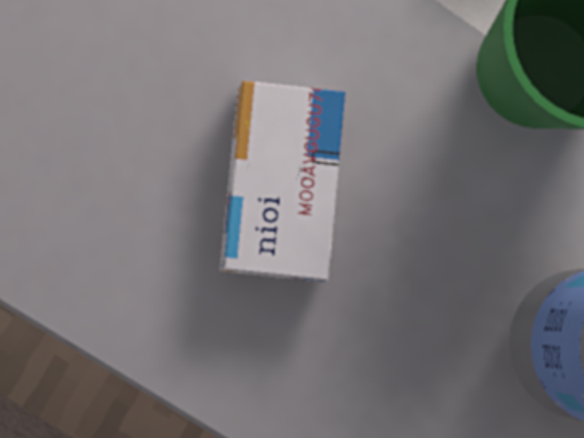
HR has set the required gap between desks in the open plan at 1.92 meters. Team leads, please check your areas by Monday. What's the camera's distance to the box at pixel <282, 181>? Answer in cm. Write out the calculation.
Physical size ≈ 7.4 cm
Edge pixels: (273, 275), (292, 86)
Apparent size = √((292 - 273)² + (275 - 86)²) = 190 px
Focal length ≈ 1860 px
Distance from the camera = focal length · physical size / apparent size = 1860 · 7.4 / 190 = 72.4 cm
